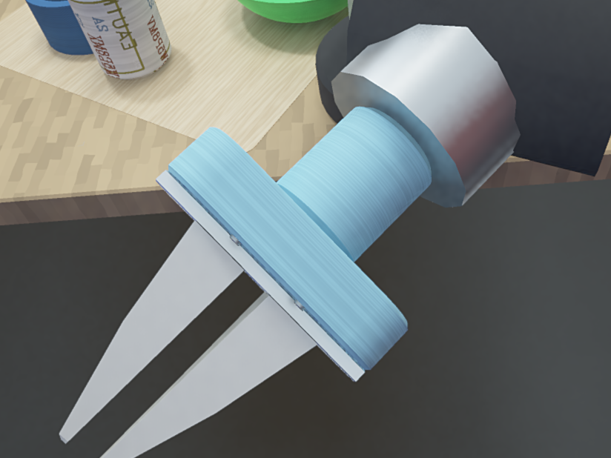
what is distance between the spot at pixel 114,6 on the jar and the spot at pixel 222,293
78.7 cm
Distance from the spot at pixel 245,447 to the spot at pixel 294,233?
85.8 cm
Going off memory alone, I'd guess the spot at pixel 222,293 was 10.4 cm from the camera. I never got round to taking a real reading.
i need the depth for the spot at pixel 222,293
118.7 cm
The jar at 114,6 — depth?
45.4 cm
